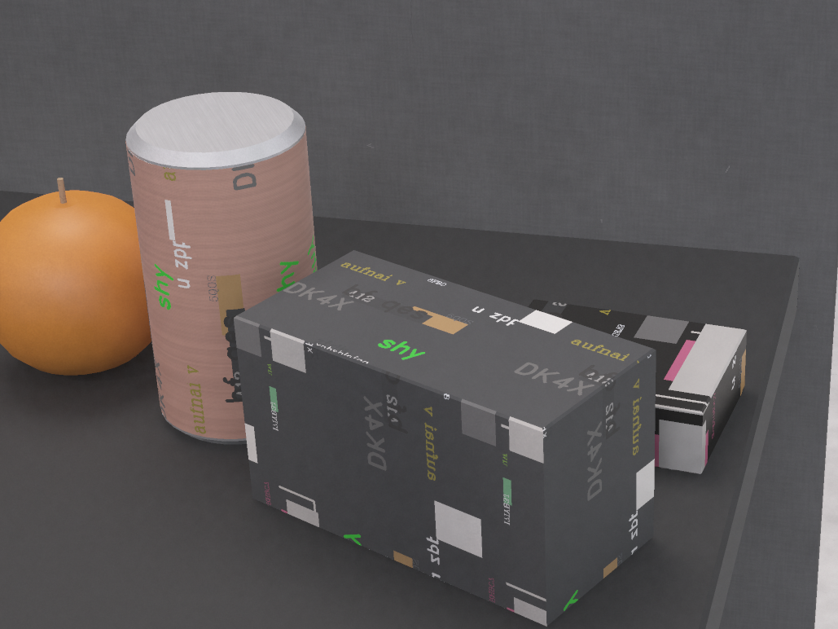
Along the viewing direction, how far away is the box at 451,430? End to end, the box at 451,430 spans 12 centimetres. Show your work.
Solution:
Actual span ≈ 12.0 cm (from the question)
Edges: (238, 368), (653, 505)
Span in pixels = √((653 − 238)² + (505 − 368)²) = 437 px
Focal length ≈ 1970 px
Depth = focal length × actual span ÷ span in pixels = 1970 × 12.0 ÷ 437 = 54.1 cm
